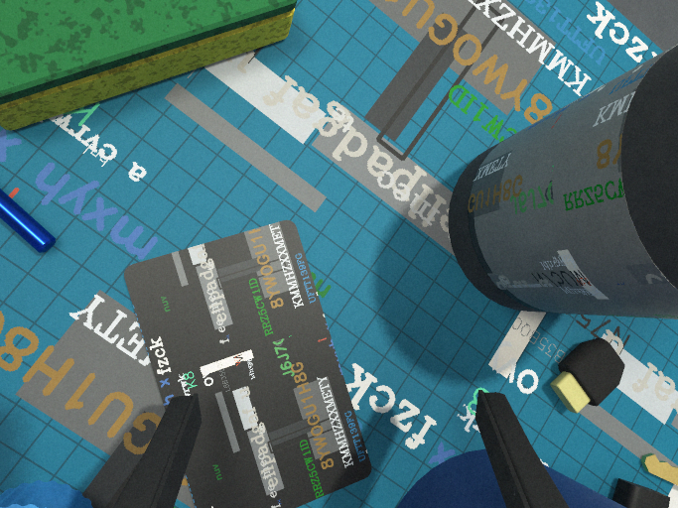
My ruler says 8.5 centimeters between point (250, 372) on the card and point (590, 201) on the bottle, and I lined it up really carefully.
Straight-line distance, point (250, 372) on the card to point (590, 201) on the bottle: 8.5 centimeters.
